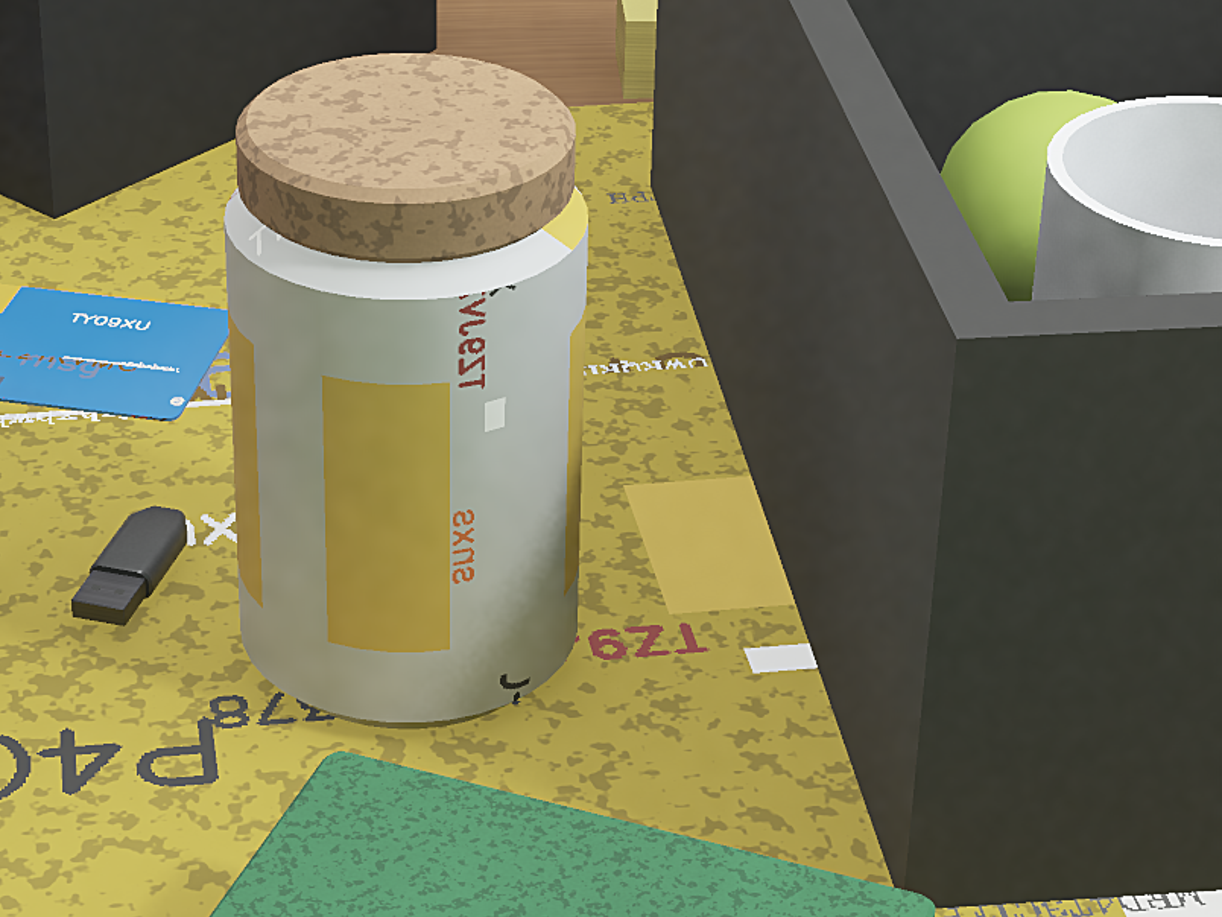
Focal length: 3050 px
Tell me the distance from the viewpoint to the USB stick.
25.4 inches

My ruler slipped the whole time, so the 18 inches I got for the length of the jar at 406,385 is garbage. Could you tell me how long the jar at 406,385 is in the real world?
5.2 inches

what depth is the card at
29.1 inches

